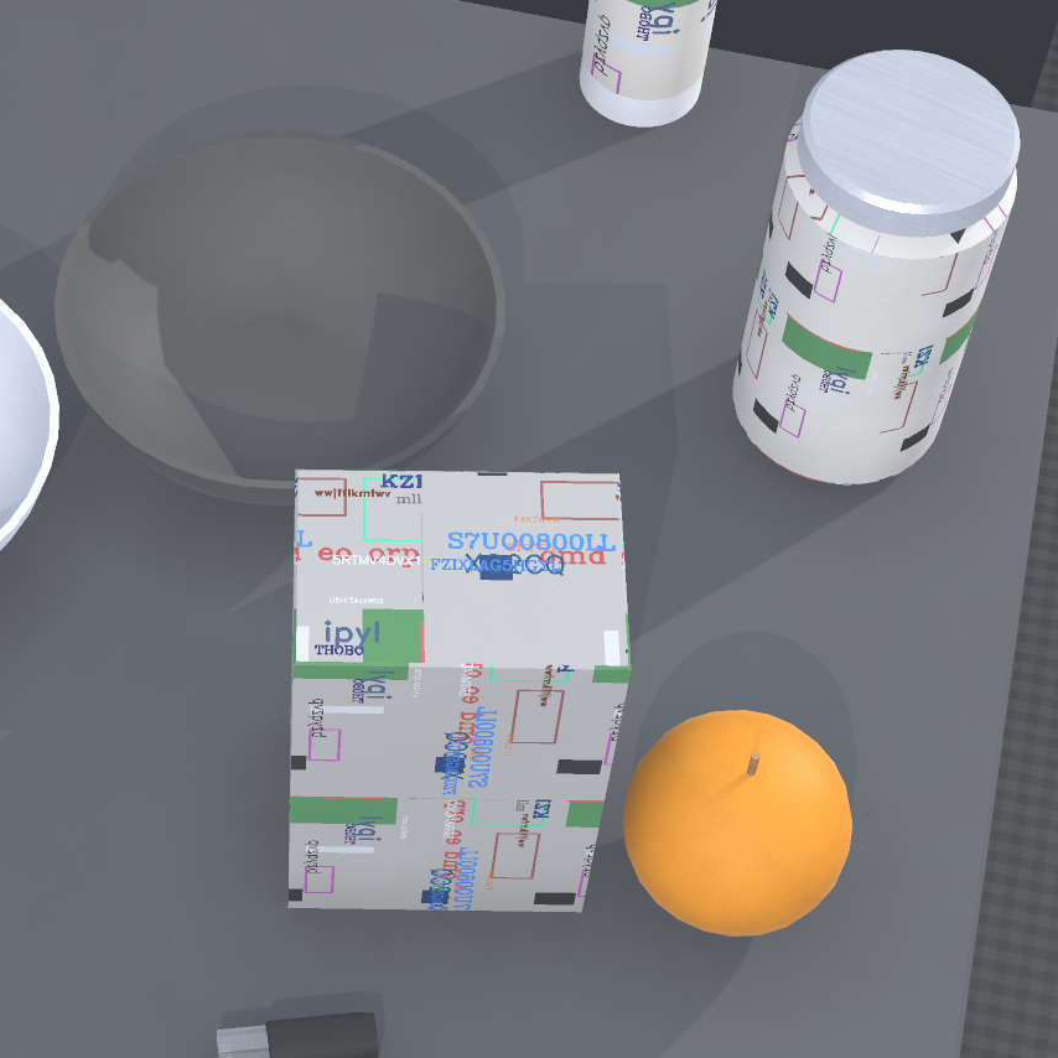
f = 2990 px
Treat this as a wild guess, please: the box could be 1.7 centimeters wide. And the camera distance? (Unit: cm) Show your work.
True size: about 9.2 cm
Opposite edges: (292, 688), (626, 693)
Size in pixels = sqrt((626 - 292)^2 + (693 - 688)^2) = 334 px
Depth = focal length * true size / size in pixels = 2990 * 9.2 / 334 = 82.4 cm
